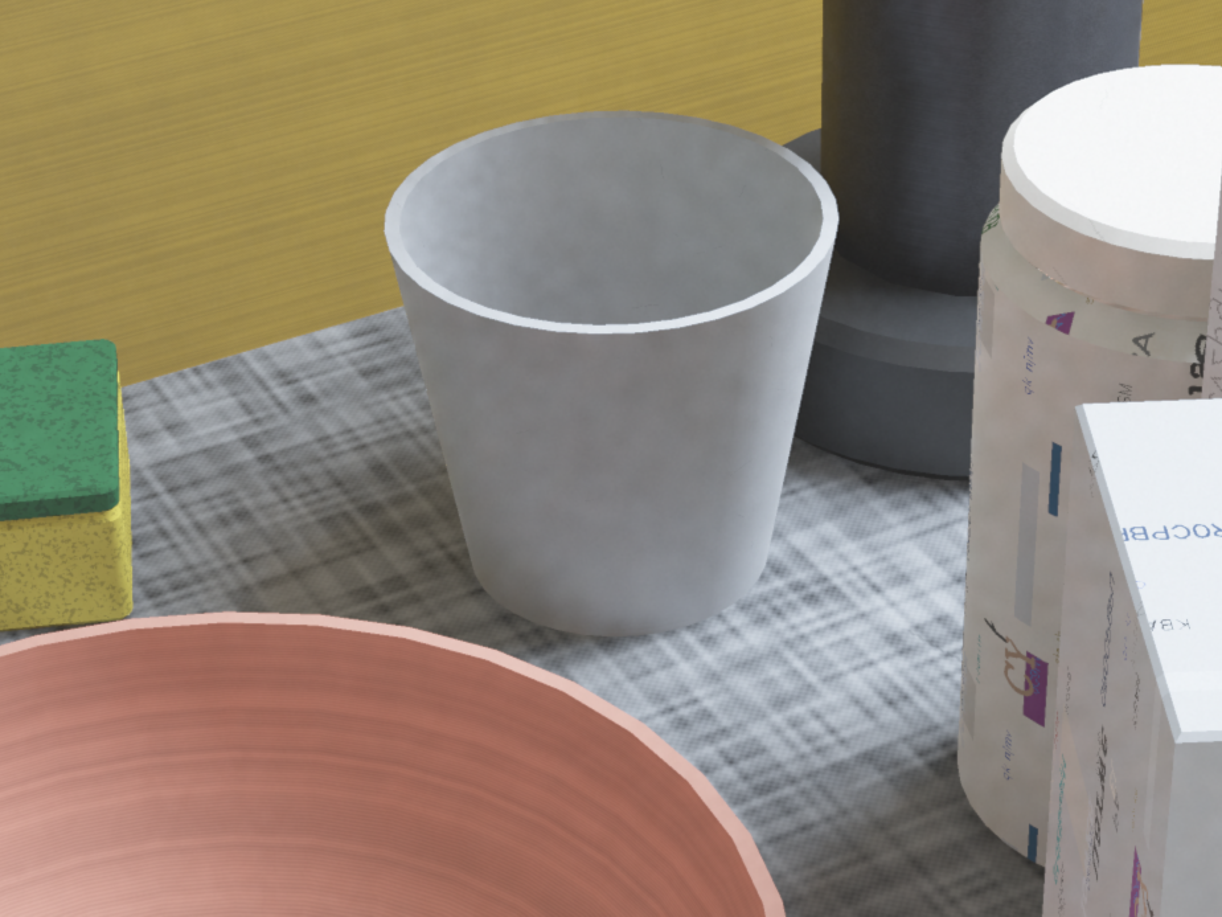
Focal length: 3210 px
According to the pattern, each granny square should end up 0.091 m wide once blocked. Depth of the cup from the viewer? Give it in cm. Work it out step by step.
Physical span ≈ 8.0 cm
Edges: (410, 327), (797, 409)
Apparent span = √((797 - 410)² + (409 - 327)²) = 396 px
Depth = focal length × physical span / apparent span = 3210 × 8.0 / 396 = 64.8 cm
